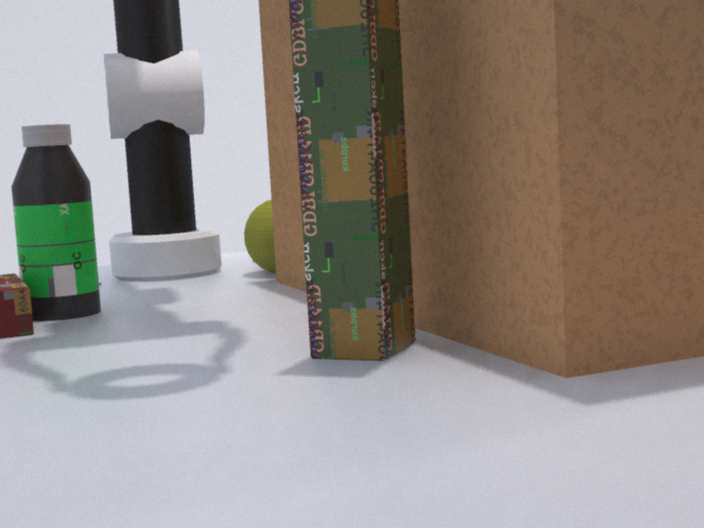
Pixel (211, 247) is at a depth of 0.852 m.
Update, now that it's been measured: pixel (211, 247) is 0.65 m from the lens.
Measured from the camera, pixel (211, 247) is 0.65 m away.
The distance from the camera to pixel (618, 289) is 0.338 m.
